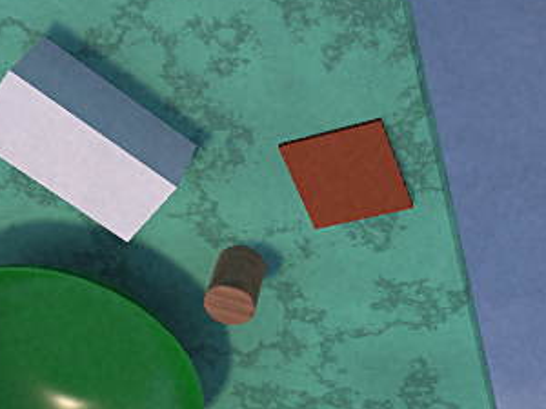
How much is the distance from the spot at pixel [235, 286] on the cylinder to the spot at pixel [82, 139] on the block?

10.9 centimetres

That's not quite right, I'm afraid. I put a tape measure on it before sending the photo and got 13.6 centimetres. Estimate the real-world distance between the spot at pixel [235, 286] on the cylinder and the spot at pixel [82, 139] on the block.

13.6 centimetres

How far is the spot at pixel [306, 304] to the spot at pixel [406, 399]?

11.6 centimetres

